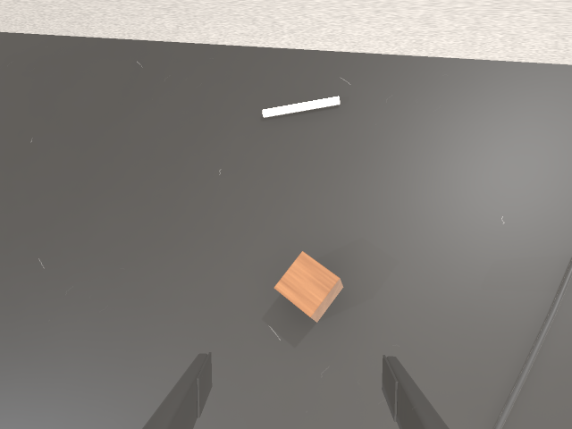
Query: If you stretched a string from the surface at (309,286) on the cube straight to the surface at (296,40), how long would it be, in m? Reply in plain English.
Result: About 1.533m.
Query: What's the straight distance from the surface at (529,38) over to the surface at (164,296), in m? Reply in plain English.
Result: My estimate is 1.57m.
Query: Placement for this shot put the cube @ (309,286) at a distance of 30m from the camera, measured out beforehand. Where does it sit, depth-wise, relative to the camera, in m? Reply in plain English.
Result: It looks closer to 0.235m, so I'd double-check that 30m.
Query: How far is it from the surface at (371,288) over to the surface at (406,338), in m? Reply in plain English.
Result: Around 0.038m.
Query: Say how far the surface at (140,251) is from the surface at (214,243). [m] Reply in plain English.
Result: Estimated: 0.063m.
